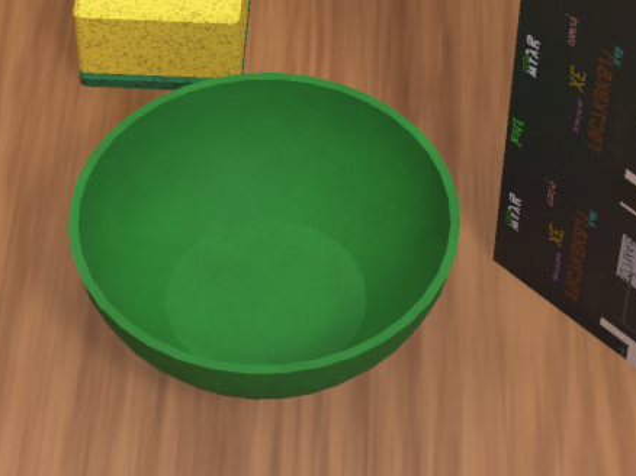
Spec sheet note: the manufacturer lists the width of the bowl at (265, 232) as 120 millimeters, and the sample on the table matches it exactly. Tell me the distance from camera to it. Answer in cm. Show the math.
Physical size ≈ 12.0 cm, as given
Opposite edges: (70, 235), (458, 235)
Size in pixels = 458 − 70 = 388 px
Focal length ≈ 2190 px
Depth = focal length × physical size / size in pixels = 2190 × 12.0 / 388 = 67.7 cm
